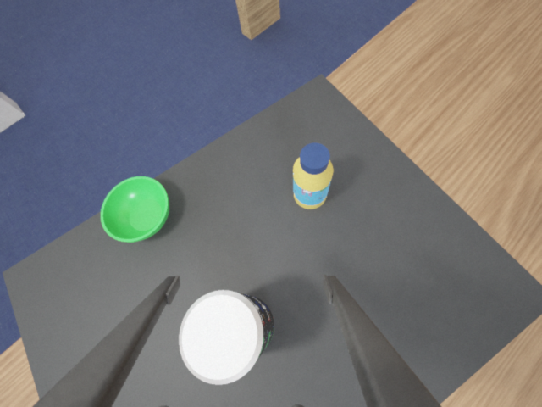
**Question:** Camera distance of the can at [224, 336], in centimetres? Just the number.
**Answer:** 21

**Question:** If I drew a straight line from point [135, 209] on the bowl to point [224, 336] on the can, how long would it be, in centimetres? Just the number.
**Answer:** 25

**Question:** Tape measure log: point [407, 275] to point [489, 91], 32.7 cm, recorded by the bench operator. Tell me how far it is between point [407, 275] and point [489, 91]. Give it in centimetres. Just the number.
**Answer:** 32.7

